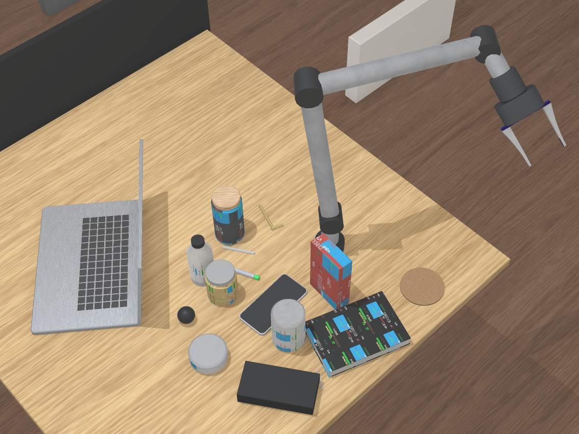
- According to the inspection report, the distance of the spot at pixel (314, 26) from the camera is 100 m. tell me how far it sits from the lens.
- It looks closer to 3.89 m, so I'd double-check that 100 m.
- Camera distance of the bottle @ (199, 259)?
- 1.97 m.
